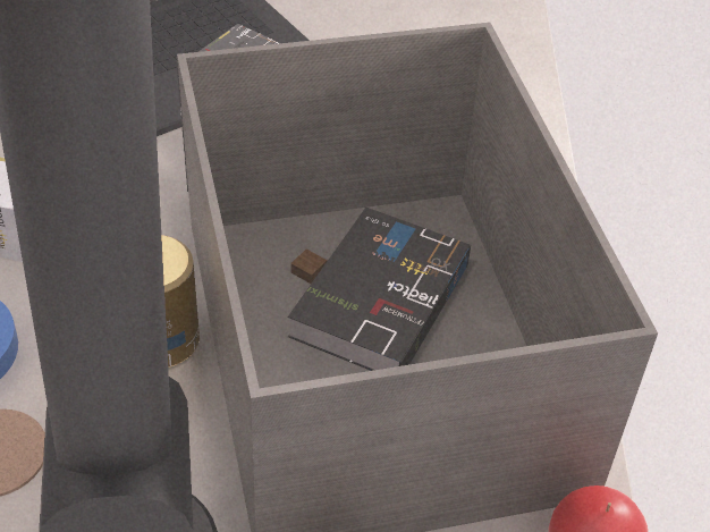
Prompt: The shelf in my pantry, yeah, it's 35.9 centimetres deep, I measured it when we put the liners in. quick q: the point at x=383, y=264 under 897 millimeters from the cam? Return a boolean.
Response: False

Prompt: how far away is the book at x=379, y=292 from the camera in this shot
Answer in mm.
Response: 1121

